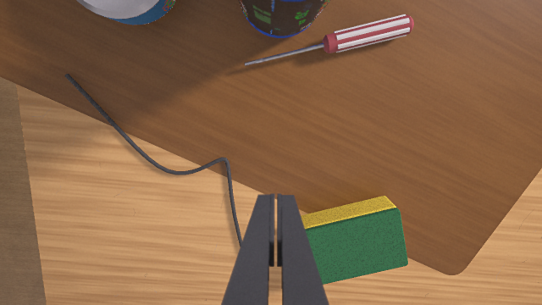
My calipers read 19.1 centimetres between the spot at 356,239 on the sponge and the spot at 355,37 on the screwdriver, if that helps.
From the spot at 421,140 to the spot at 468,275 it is 18.3 centimetres.
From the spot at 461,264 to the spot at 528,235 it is 8.1 centimetres.
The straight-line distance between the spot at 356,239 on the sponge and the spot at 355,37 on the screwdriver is 19.1 centimetres.
